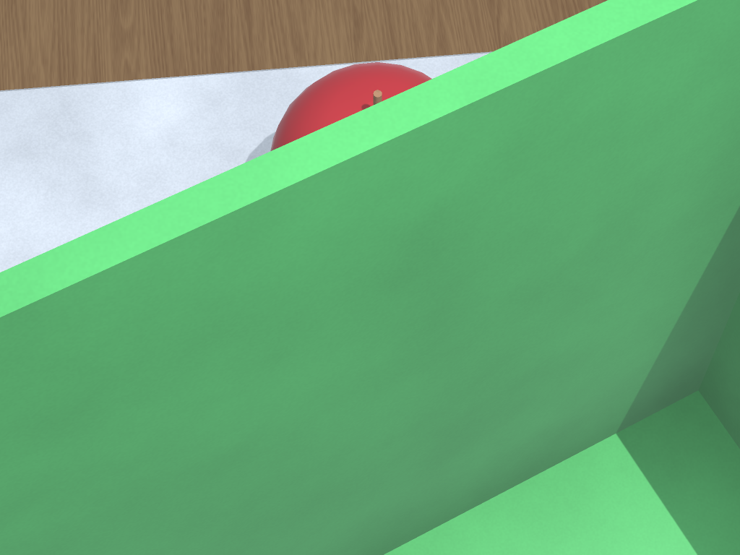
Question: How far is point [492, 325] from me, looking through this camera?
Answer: 38.5 centimetres

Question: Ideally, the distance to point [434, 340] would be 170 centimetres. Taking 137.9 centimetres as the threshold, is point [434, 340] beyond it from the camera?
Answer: no

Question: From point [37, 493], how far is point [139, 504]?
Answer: 3.4 centimetres

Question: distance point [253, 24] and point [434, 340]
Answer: 109.1 centimetres

